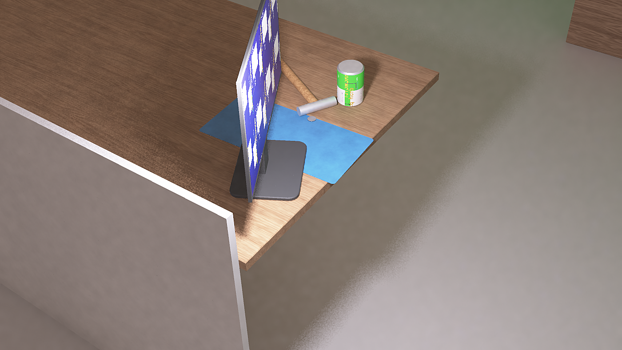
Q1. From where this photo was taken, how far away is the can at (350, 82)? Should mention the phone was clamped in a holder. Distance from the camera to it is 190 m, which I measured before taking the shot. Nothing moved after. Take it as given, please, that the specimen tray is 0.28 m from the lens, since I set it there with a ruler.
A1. 190 m can't be right. It looks like about 2.03 m.

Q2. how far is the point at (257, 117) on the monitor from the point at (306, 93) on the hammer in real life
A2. approx. 0.48 m

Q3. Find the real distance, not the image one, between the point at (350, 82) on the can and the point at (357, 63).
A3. approx. 0.06 m

